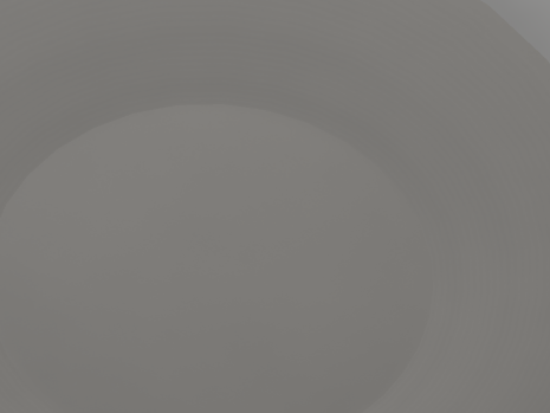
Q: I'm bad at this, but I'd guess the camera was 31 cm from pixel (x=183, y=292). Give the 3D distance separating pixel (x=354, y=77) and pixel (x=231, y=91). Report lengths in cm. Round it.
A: approximately 3 cm
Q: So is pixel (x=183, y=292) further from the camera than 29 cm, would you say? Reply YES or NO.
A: NO
